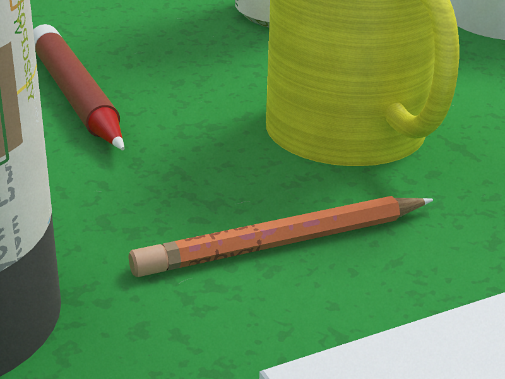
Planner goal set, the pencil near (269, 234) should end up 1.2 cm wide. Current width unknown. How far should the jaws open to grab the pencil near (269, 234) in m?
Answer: Just about 0.01 m.
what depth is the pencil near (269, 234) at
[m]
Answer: Depth: 0.367 m.
